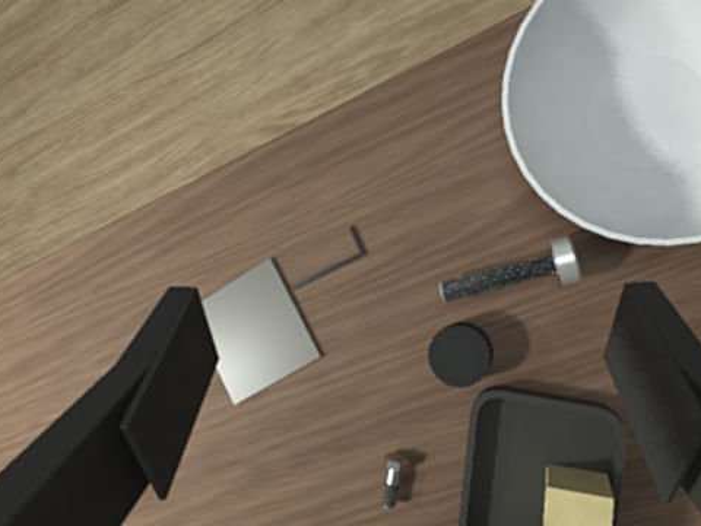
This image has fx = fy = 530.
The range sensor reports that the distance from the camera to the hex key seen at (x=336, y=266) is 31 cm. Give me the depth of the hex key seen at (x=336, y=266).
31 cm
